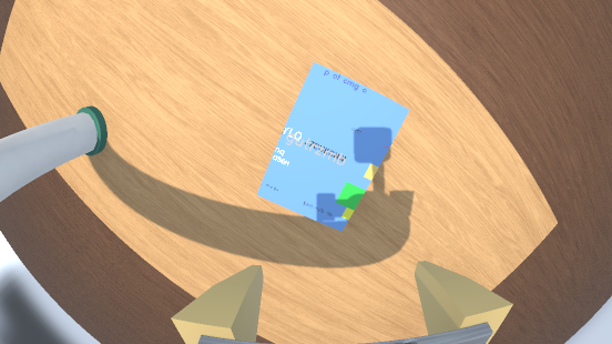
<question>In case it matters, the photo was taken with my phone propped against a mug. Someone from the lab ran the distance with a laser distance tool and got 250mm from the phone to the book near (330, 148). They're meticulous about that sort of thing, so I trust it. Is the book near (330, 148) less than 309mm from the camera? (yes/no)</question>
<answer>yes</answer>
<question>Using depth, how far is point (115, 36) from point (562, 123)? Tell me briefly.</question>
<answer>Between point (115, 36) and point (562, 123), the distance is 1549mm.</answer>
